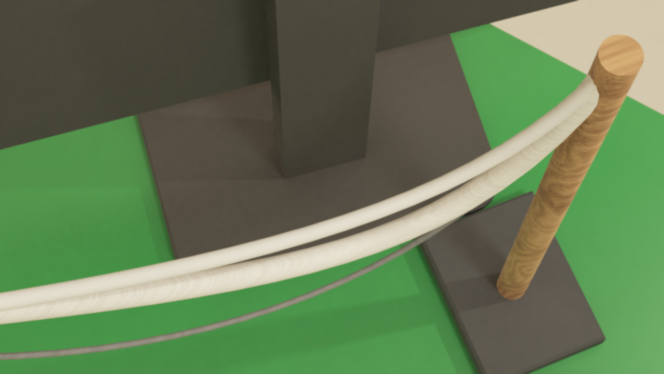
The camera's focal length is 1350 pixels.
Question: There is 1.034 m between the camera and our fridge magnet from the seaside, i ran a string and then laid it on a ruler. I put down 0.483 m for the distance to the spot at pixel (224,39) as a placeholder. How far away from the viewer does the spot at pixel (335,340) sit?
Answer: Somewhere near 0.853 m.

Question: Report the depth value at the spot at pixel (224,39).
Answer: I'd estimate 0.736 m.

